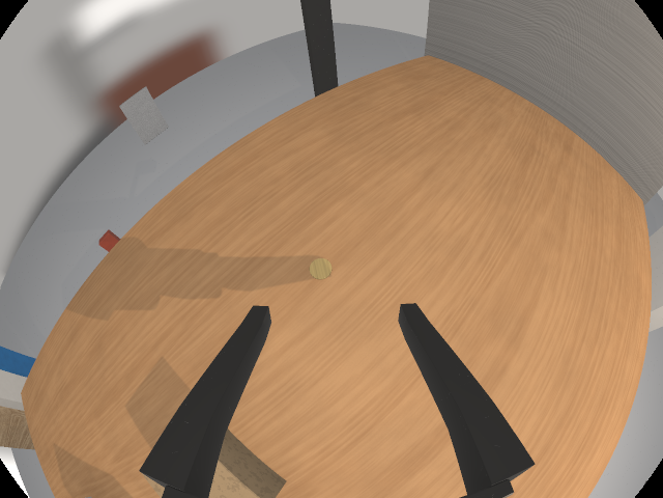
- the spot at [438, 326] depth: 6.8 inches
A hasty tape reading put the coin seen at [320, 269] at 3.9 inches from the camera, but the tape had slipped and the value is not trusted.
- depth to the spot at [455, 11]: 12.2 inches
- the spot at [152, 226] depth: 9.8 inches
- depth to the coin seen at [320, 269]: 8 inches
